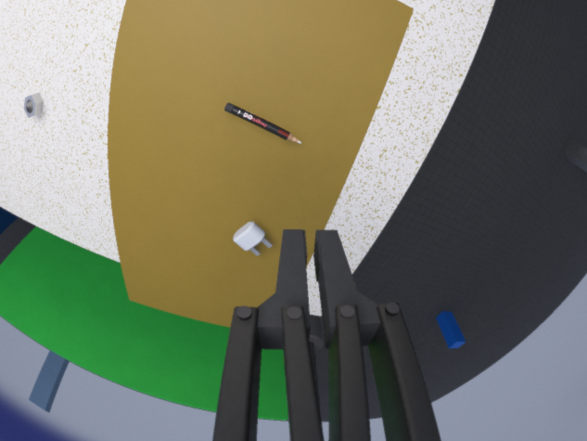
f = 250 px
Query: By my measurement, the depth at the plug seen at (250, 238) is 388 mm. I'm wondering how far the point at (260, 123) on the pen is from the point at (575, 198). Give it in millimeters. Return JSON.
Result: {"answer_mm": 2991}
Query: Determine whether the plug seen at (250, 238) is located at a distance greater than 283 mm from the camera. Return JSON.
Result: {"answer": true}
